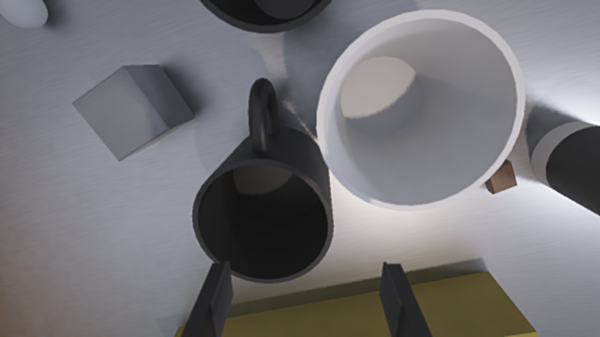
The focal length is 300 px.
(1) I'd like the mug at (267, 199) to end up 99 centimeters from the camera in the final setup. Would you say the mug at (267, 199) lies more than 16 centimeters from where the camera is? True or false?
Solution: True
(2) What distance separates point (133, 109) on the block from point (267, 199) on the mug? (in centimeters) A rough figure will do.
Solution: 11
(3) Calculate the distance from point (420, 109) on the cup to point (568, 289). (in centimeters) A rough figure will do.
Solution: 21
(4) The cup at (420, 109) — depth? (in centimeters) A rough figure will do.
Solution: 20
